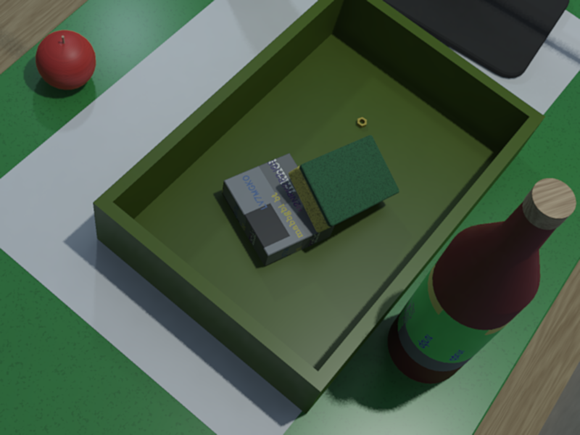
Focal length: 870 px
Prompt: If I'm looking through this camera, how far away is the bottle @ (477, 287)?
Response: approx. 64.9 centimetres

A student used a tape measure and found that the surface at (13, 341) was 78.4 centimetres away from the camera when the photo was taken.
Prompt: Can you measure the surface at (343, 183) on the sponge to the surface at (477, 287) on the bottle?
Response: approx. 22.5 centimetres

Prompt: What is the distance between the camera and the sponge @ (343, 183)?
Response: approx. 83.8 centimetres

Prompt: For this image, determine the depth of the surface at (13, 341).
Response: 78.4 centimetres

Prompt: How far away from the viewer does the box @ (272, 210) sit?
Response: approx. 84.7 centimetres

